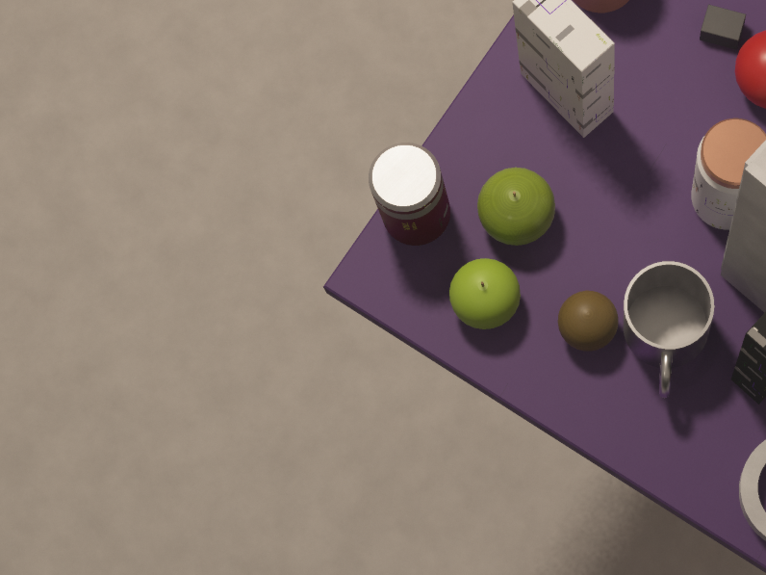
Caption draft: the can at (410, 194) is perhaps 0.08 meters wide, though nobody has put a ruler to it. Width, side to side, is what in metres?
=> 0.06 meters
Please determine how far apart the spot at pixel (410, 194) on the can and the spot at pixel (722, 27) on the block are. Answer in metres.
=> 0.37 meters
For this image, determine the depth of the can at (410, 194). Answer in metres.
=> 1.7 meters
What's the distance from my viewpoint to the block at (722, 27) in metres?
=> 1.85 meters
